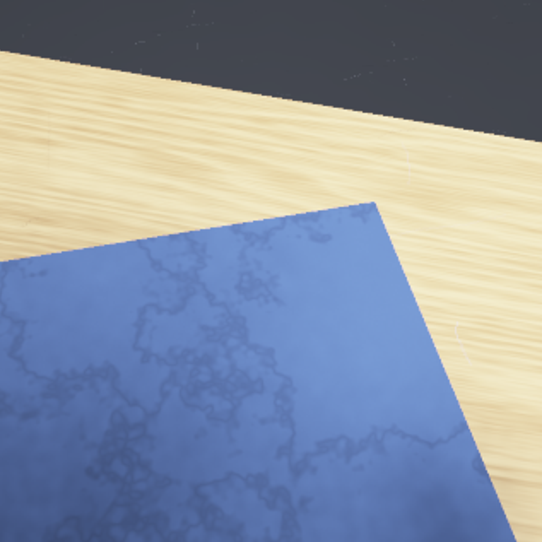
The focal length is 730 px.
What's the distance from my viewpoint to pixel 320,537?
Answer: Approx. 144 mm
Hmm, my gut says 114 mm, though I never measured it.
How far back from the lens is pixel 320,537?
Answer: Approx. 144 mm
